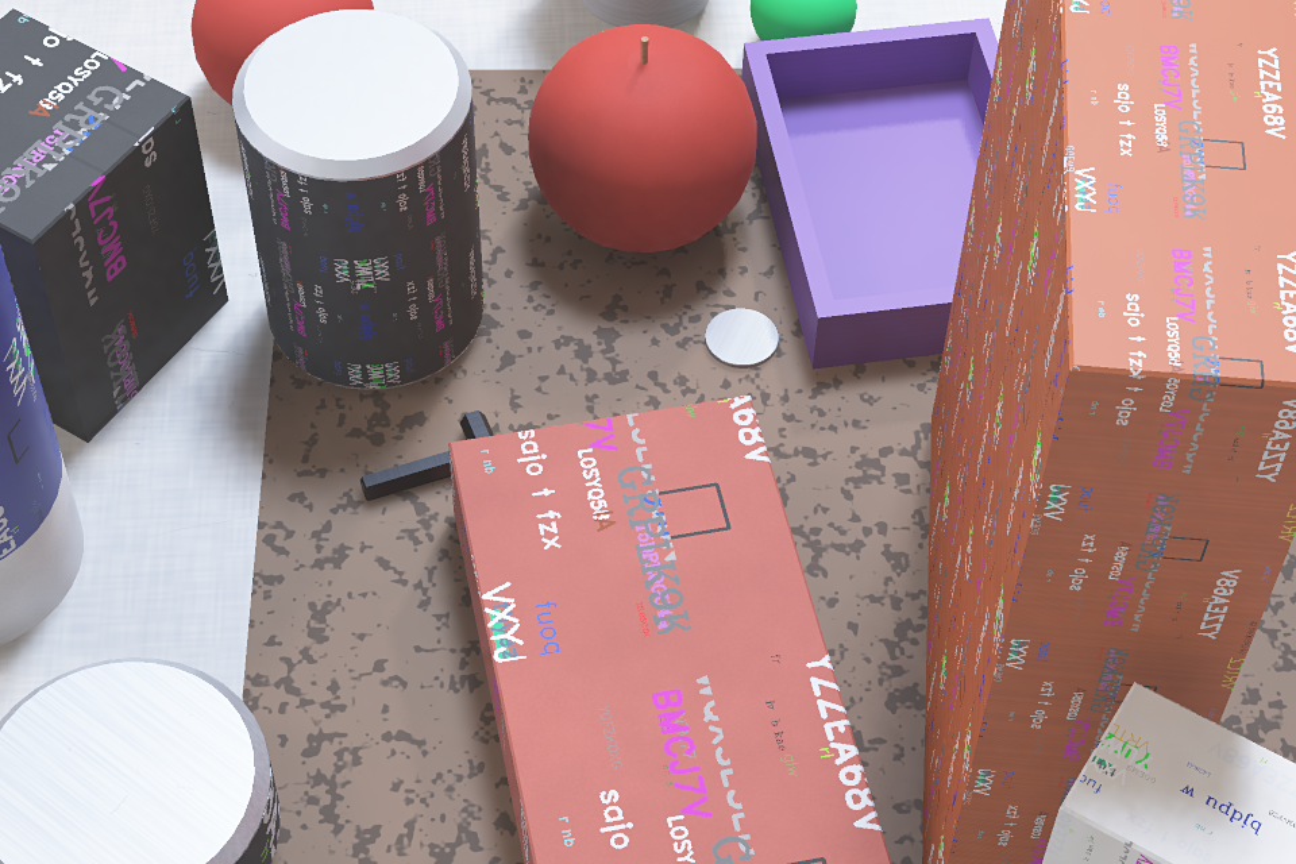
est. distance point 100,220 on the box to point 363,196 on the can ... 8.4 centimetres
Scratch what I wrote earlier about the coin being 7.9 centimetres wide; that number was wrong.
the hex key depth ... 78.2 centimetres
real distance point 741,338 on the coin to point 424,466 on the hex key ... 12.1 centimetres
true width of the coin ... 2.5 centimetres
